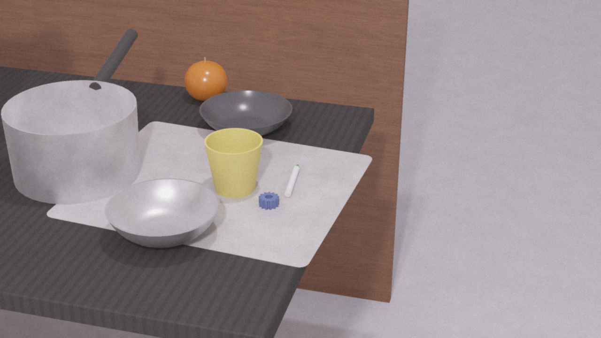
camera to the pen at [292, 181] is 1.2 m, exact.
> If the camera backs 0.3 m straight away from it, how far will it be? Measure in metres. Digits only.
1.5
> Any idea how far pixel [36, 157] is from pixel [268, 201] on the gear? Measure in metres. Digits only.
0.28
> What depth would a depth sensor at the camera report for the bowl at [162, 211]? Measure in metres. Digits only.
1.14
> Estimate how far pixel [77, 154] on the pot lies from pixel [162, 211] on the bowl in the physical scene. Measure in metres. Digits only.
0.12
